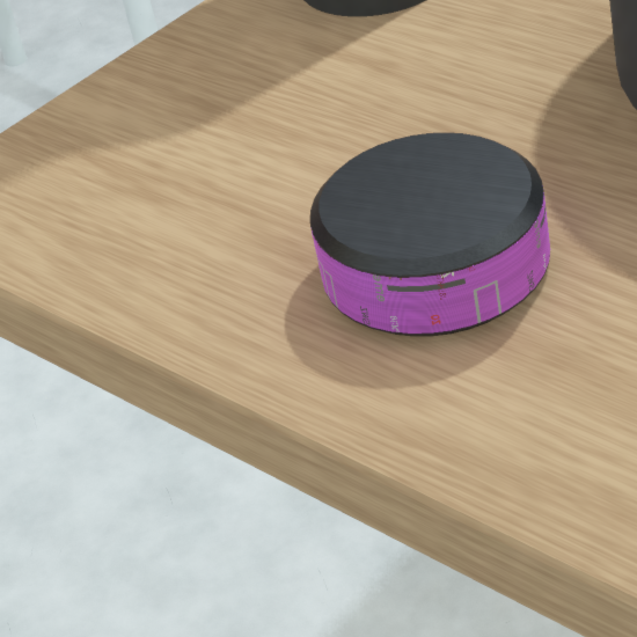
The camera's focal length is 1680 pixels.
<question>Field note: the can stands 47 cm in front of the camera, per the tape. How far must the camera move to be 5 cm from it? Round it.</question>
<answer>42 cm</answer>
